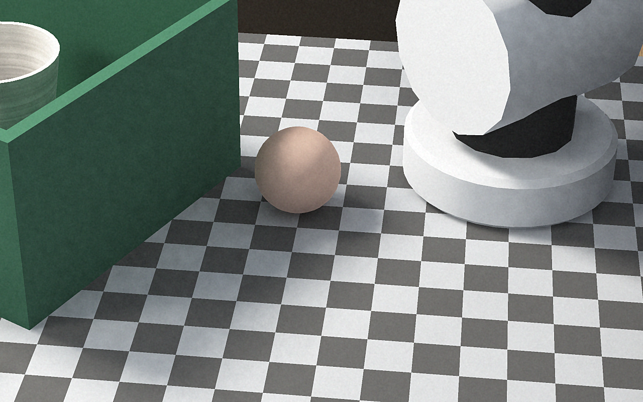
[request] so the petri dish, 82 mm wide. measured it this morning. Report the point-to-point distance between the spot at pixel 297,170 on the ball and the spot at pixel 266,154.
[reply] 23 mm
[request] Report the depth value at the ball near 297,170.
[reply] 928 mm
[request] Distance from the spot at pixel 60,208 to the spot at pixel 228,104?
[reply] 155 mm
